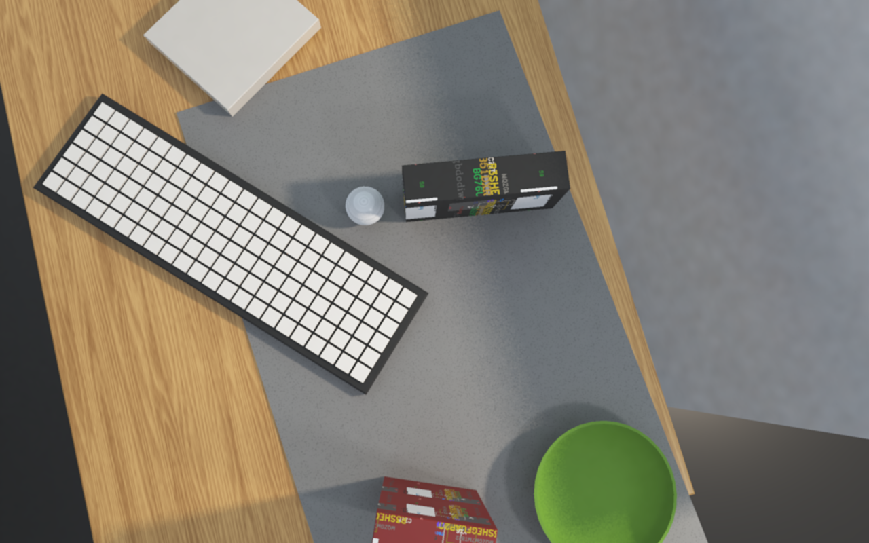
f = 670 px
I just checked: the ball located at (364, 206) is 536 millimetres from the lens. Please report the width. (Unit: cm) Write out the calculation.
Distance ~ 53.6 cm (from the question)
Opposite edges: (345, 206), (383, 206)
Apparent size = 383 - 345 = 38 px
Physical size = distance * apparent size / focal length = 53.6 * 38 / 670 = 3.0 cm
